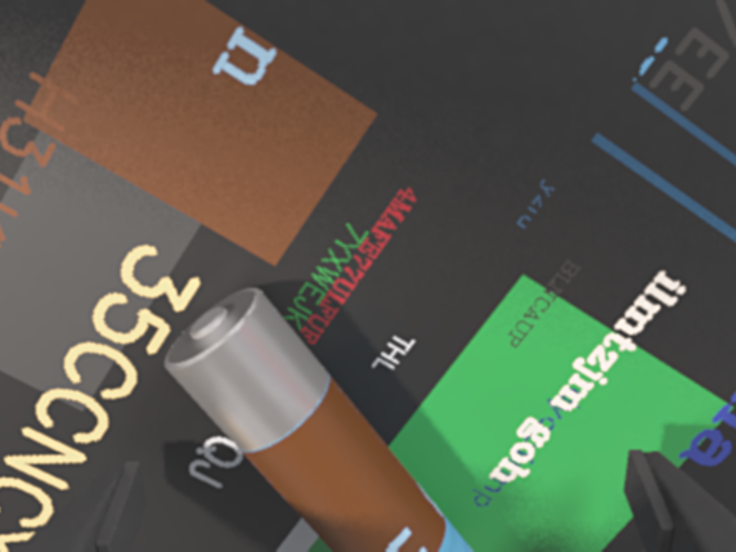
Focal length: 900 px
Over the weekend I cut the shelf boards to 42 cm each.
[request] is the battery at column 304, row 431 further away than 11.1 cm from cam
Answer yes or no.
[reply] Yes
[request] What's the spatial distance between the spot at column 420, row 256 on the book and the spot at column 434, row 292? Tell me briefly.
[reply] Somewhere around 0.7 cm.
